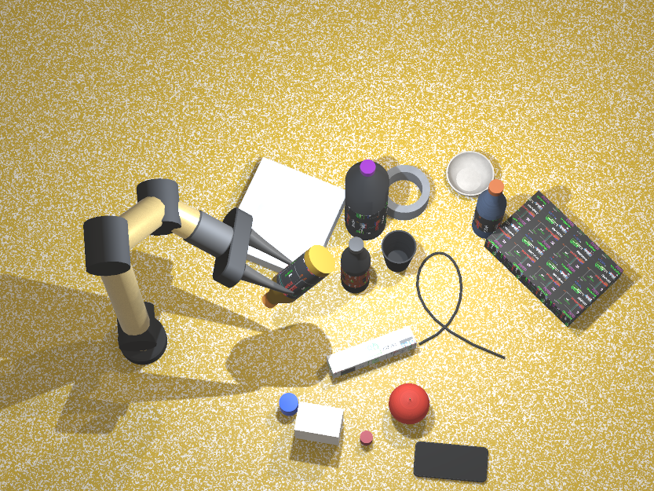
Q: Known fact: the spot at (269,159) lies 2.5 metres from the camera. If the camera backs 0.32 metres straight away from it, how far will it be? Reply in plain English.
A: It works out to 2.82 metres.
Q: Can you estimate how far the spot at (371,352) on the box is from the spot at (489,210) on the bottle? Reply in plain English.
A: I get 0.28 metres.
